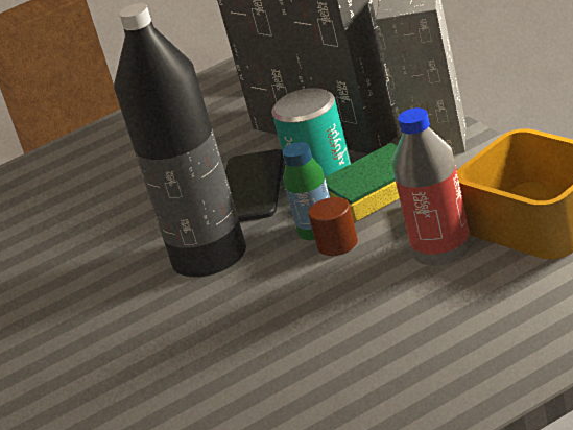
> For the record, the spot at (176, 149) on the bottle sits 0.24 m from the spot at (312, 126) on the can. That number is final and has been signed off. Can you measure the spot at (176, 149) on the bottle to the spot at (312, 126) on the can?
Measured in 3D, the distance from the spot at (176, 149) on the bottle to the spot at (312, 126) on the can is 0.24 m.
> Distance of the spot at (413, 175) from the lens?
Measured from the camera, the spot at (413, 175) is 2.1 m away.
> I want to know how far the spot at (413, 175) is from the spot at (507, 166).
Measured point to point, the spot at (413, 175) and the spot at (507, 166) are 0.22 m apart.
